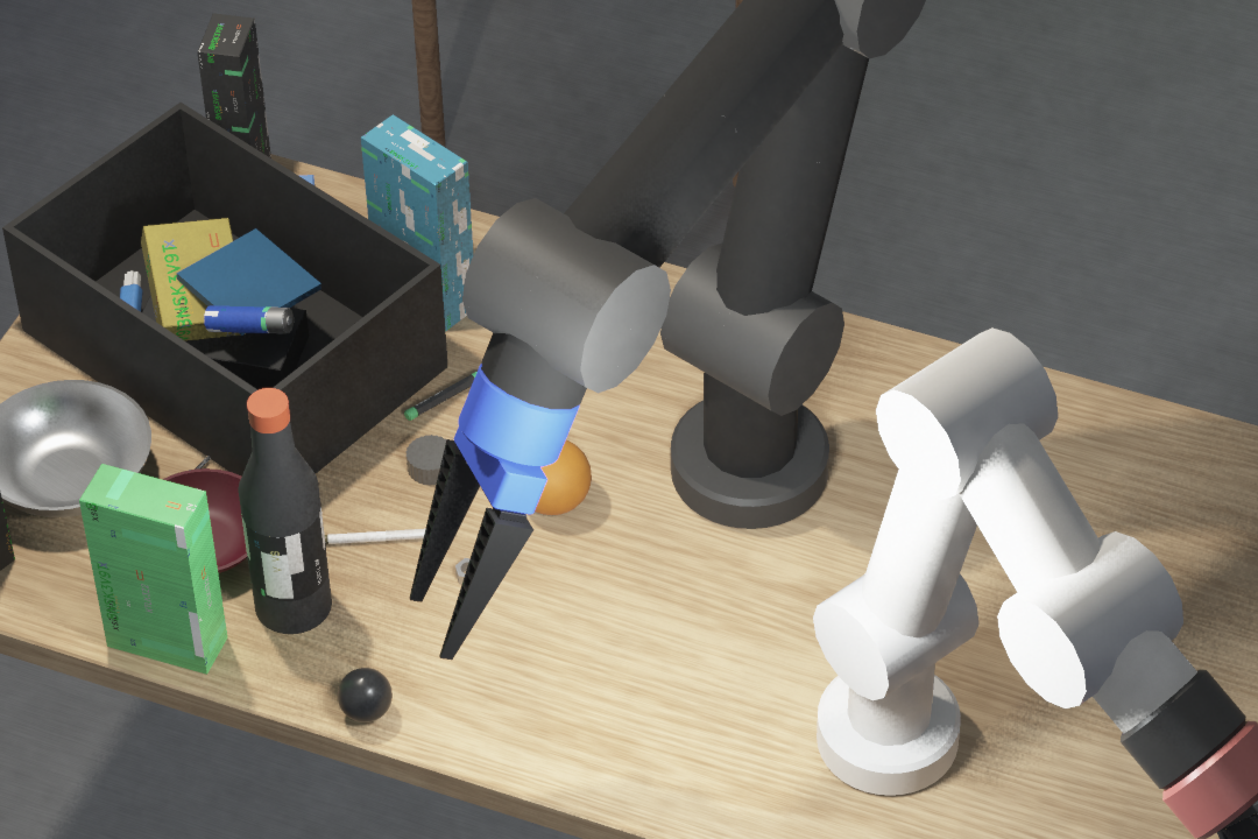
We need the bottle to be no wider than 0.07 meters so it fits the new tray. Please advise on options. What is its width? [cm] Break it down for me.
Depth ≈ 259.9 cm
Opposite edges: (241, 515), (321, 506)
Size in pixels = √((321 − 241)² + (515 − 506)²) = 81 px
Focal length ≈ 3460 px
Physical size = depth × size in pixels / focal length = 259.9 × 81 / 3460 = 6.1 cm
